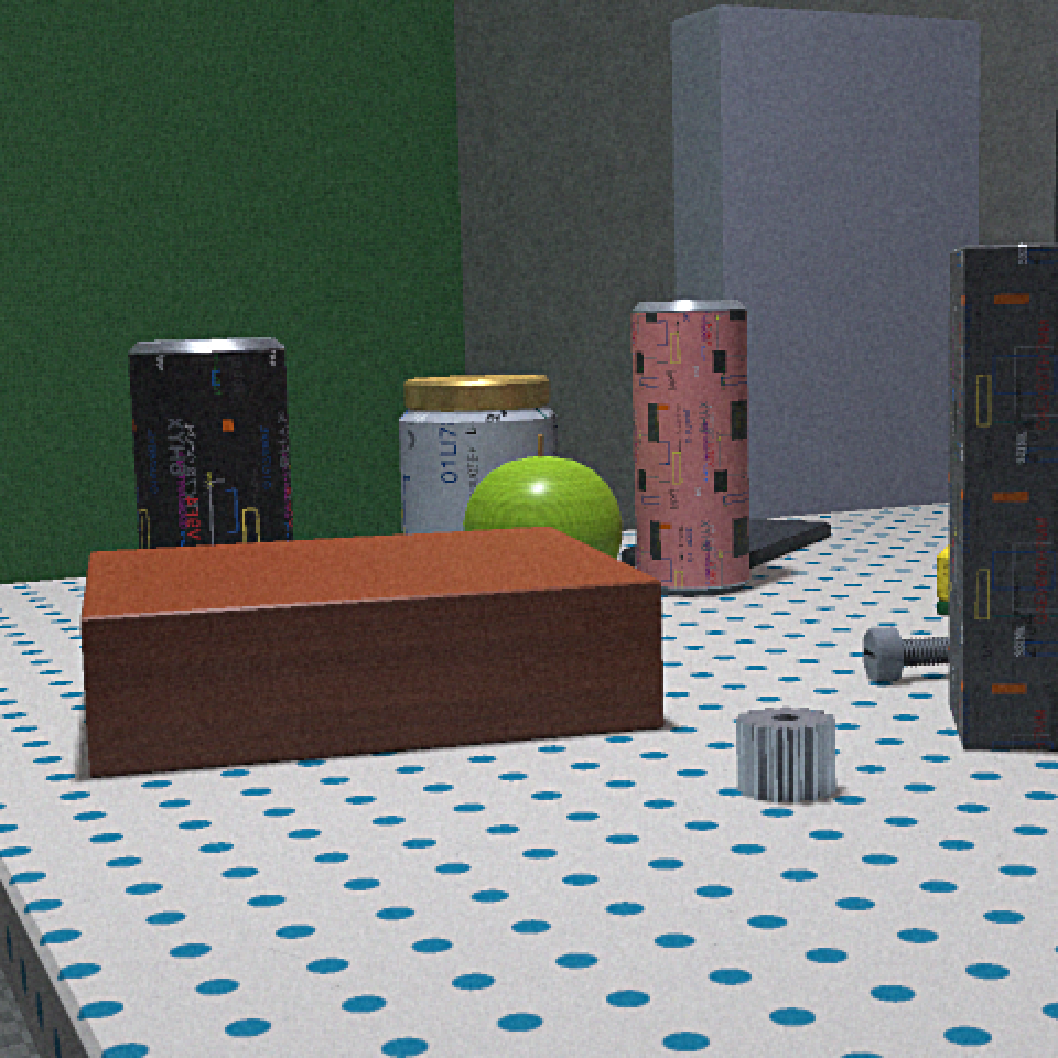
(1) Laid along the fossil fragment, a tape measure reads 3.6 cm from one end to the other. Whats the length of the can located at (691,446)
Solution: Roughly 13.2 cm.
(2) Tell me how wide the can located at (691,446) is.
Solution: Around 5.1 cm across.
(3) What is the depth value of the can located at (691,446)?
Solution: It's roughly 78.7 cm from the lens.
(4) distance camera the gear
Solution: Approximately 46.8 cm.
